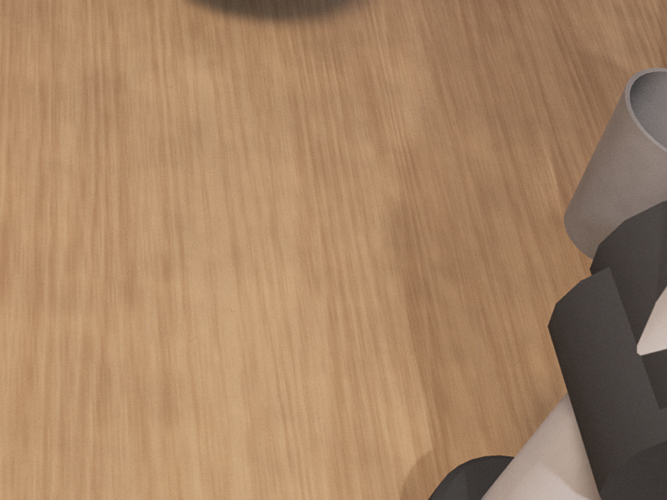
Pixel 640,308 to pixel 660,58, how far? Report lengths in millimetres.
approx. 506 millimetres
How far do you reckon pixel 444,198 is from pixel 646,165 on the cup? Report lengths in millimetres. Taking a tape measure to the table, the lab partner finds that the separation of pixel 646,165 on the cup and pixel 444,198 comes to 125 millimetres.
125 millimetres
